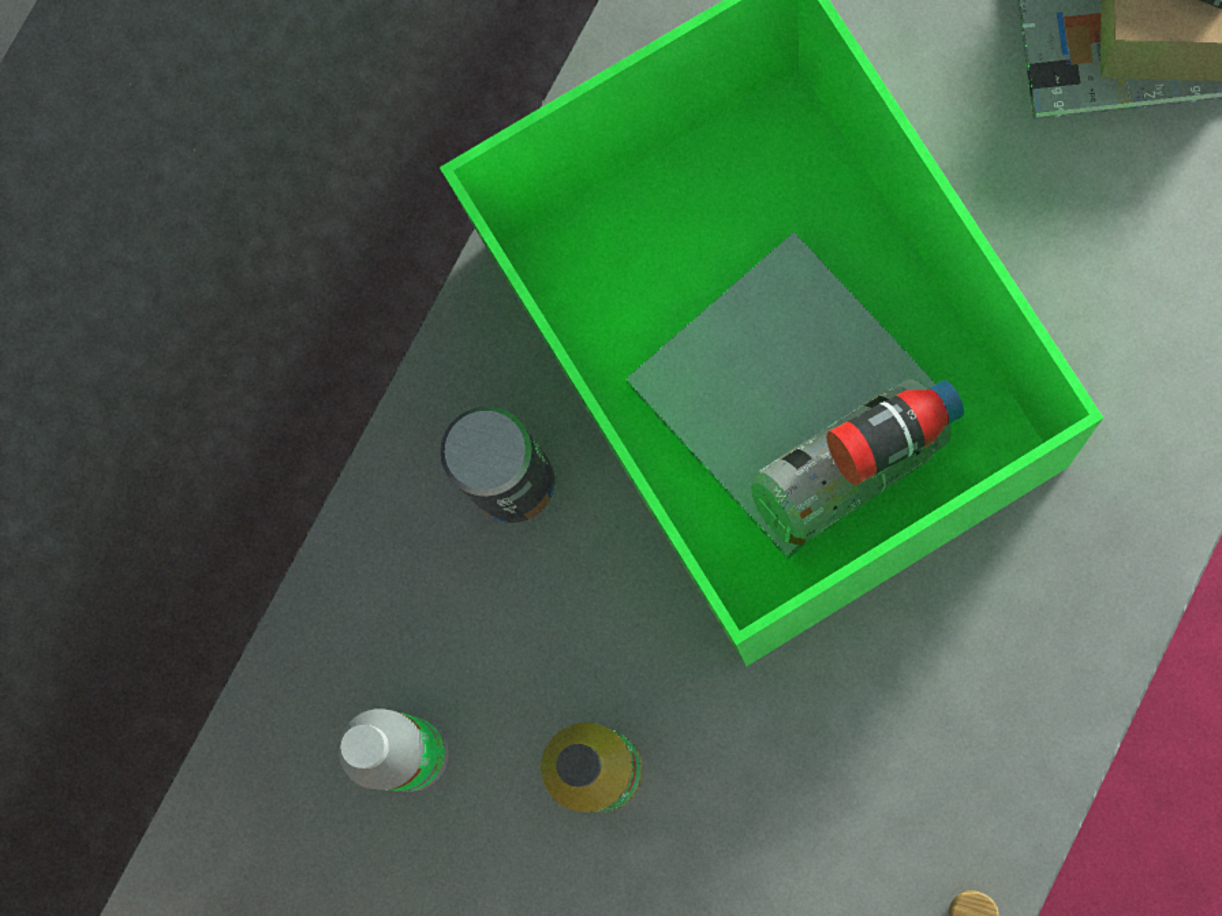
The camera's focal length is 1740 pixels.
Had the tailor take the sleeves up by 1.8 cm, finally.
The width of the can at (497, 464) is 6 cm.
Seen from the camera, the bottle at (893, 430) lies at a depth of 124 cm.
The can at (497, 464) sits 126 cm from the camera.
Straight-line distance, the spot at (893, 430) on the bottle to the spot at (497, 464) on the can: 29 cm.
